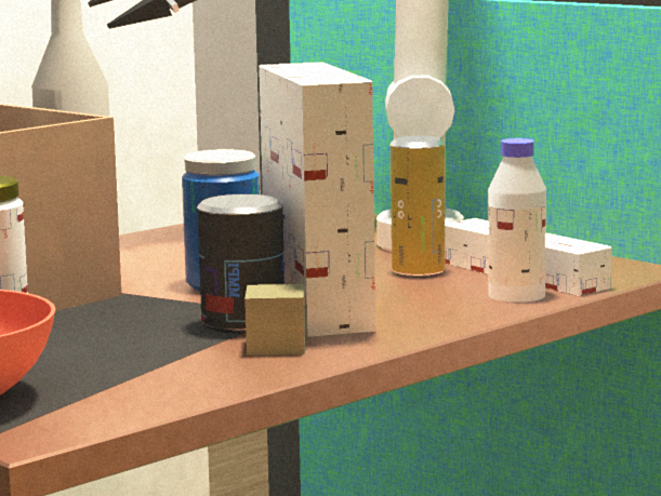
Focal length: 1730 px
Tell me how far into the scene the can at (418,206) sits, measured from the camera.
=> Roughly 1.7 m.
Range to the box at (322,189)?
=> Roughly 1.5 m from the viewpoint.
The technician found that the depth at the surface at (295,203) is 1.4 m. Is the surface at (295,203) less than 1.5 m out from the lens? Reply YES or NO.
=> YES.
